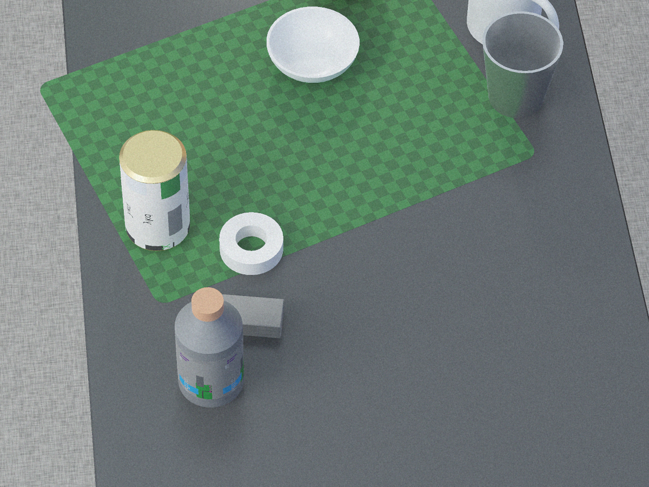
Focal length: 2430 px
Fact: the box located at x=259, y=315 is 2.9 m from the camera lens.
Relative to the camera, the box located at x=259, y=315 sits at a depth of 2.9 m.
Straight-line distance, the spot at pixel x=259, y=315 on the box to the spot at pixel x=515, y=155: 0.4 m.
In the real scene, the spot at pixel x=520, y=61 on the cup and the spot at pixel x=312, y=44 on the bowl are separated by 0.3 m, point to point.
